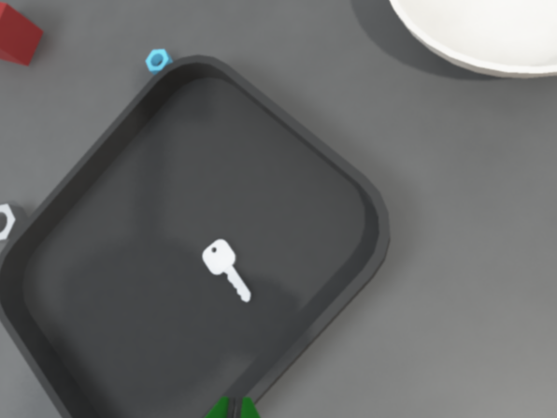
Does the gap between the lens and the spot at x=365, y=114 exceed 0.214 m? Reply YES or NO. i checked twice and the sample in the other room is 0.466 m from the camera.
YES.
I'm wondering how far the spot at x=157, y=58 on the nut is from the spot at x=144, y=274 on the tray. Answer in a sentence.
The spot at x=144, y=274 on the tray and the spot at x=157, y=58 on the nut are 0.156 m apart.
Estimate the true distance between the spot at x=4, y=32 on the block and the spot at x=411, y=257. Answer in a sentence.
A string stretched from the spot at x=4, y=32 on the block to the spot at x=411, y=257 would measure 0.337 m.
